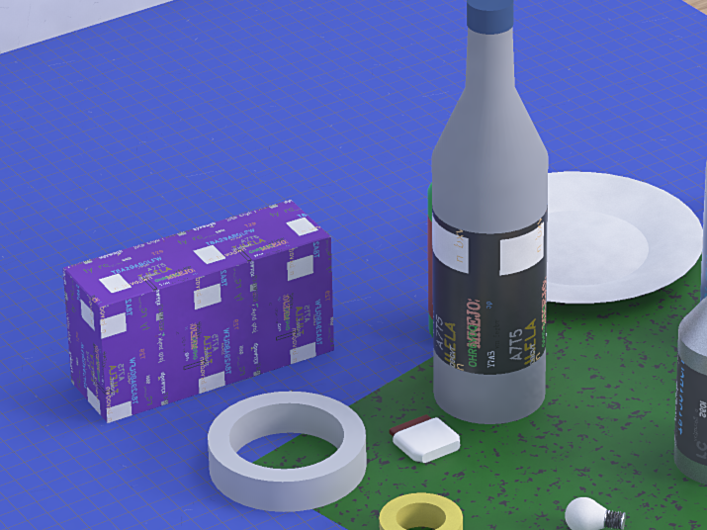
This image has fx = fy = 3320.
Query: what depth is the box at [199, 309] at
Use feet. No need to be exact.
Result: 7 ft
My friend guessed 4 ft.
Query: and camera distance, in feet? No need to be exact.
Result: 7 ft
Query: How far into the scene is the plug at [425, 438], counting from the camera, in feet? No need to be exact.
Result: 7 ft
